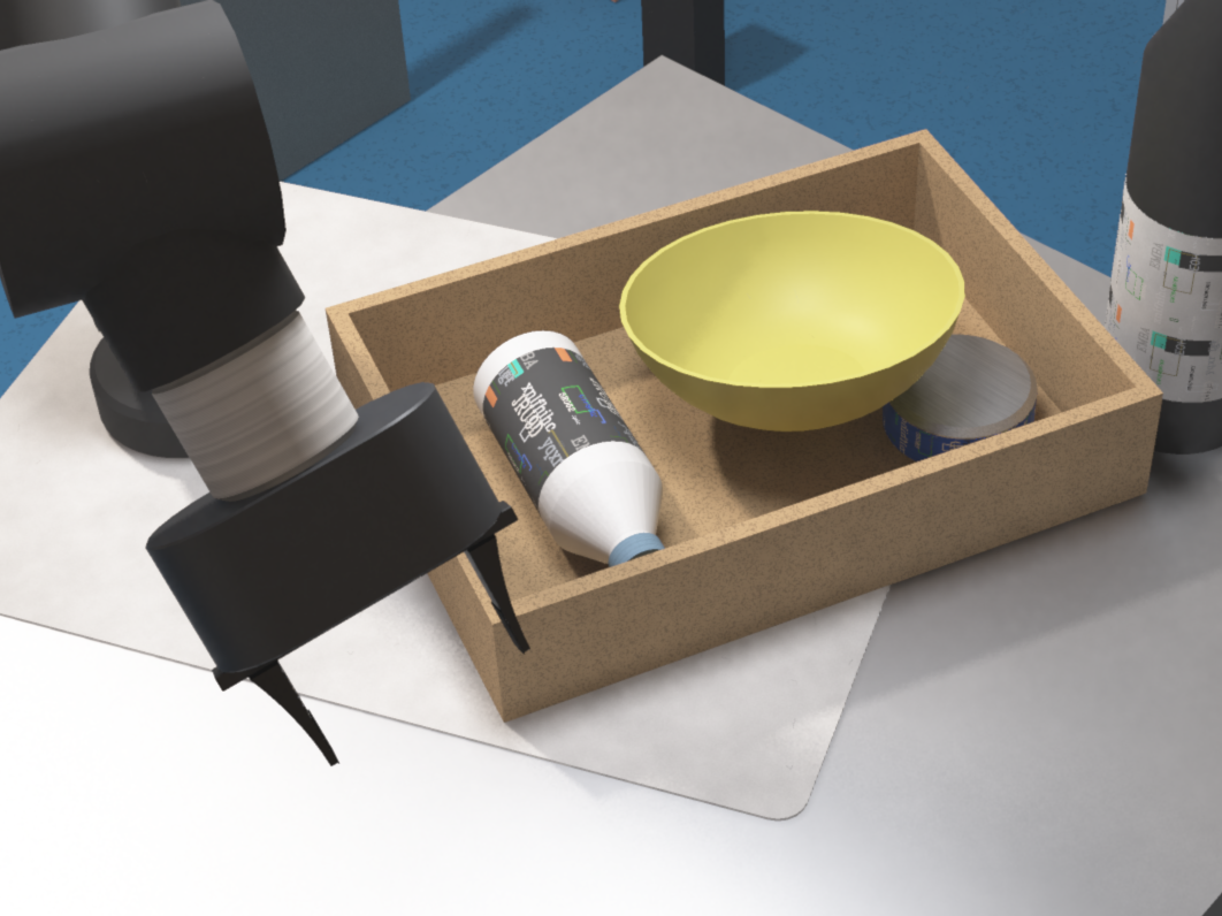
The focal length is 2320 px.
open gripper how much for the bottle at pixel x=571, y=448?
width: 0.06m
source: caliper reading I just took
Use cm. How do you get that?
Actual size = 6.0 cm (from the question)
There's nothing to calculate: the width is 6.0 cm.
